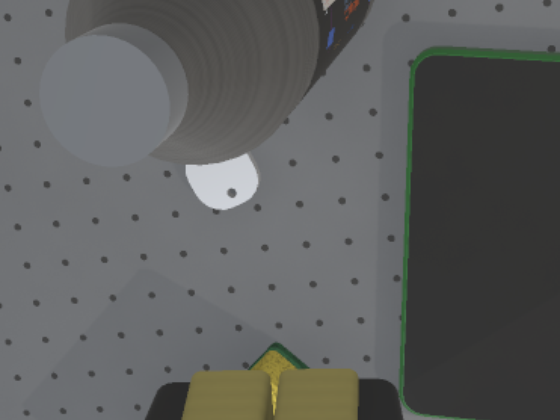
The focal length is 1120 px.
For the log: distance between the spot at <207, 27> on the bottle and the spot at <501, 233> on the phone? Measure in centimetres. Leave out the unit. 19.5
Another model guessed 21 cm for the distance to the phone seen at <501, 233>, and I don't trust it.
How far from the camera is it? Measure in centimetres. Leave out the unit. 42.7
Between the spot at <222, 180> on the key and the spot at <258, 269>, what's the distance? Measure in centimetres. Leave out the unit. 4.2
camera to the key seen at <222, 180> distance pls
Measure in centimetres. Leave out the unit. 45.1
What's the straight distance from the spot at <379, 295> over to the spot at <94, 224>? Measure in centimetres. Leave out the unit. 12.2
